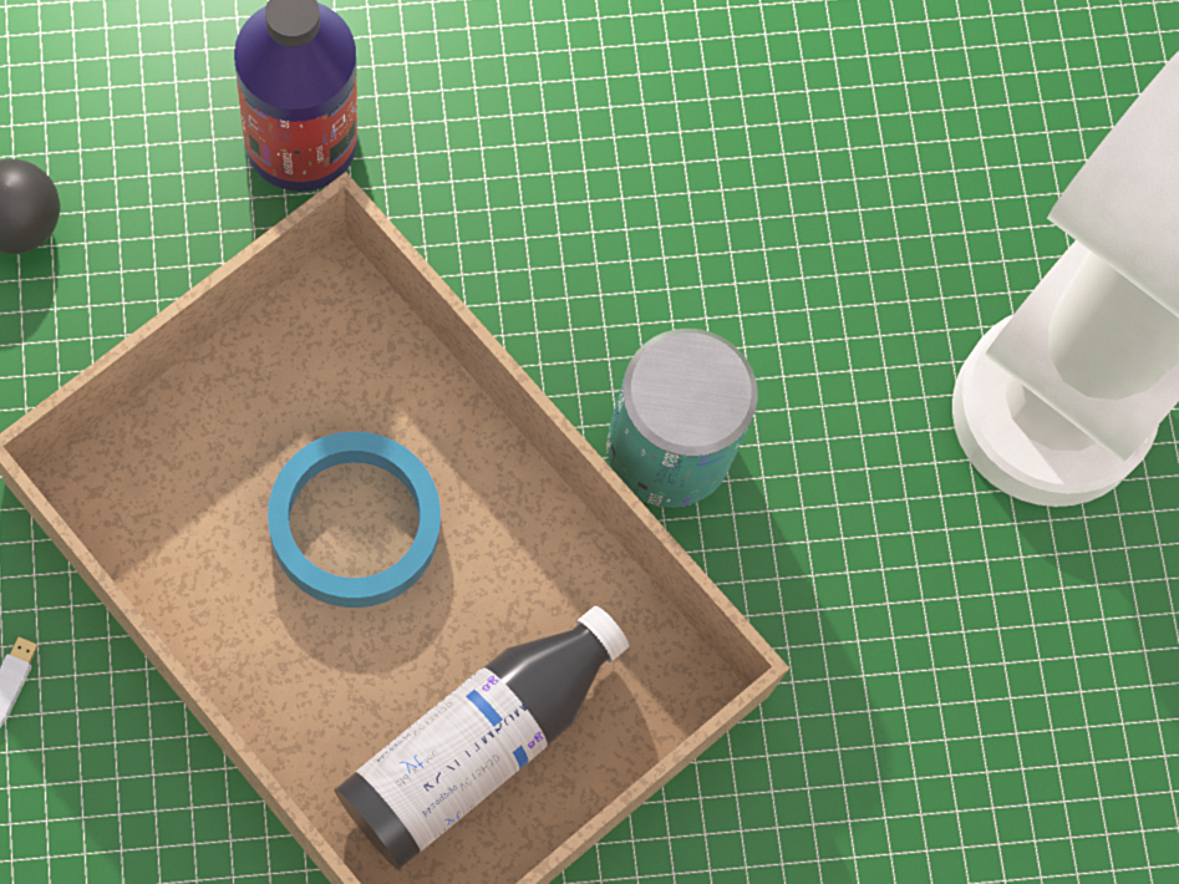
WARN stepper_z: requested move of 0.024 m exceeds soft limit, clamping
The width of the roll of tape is 0.1 m.
